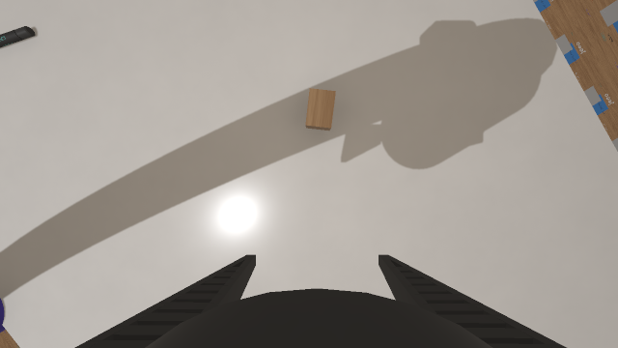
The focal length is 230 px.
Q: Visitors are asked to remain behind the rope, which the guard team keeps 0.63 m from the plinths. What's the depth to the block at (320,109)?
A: 0.24 m
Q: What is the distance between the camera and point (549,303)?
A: 0.28 m
